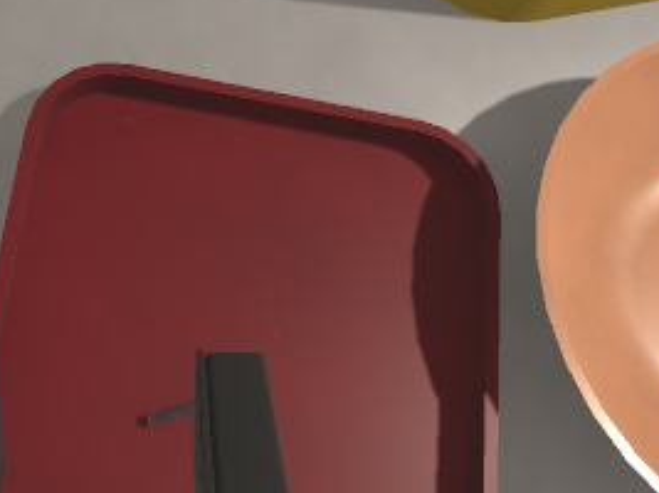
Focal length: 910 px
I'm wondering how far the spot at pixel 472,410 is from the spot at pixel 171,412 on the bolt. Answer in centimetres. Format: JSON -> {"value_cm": 8.3}
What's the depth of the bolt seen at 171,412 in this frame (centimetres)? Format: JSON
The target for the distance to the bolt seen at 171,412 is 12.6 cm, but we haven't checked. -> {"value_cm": 23.3}
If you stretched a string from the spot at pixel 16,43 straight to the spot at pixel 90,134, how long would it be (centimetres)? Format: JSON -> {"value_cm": 3.8}
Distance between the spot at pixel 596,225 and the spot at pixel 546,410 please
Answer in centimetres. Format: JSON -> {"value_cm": 5.8}
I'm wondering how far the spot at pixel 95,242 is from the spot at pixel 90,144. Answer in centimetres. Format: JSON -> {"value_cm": 3}
